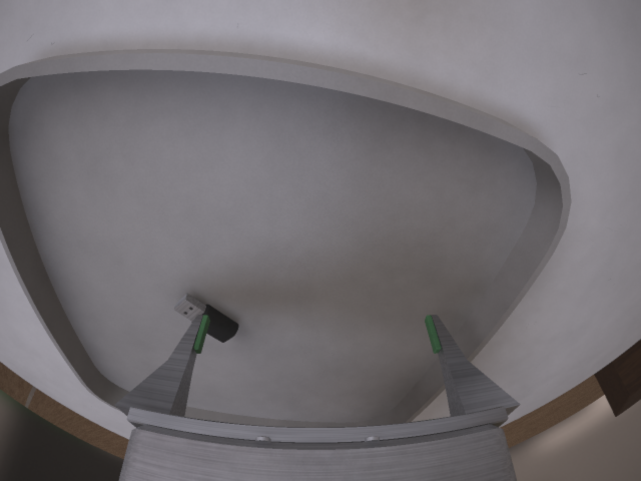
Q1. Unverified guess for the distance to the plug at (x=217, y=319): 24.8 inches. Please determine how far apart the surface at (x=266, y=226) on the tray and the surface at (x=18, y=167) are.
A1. 5.1 inches

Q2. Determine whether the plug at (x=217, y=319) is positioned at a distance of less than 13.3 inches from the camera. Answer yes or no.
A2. yes

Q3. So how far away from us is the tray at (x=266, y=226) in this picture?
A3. 4.8 inches

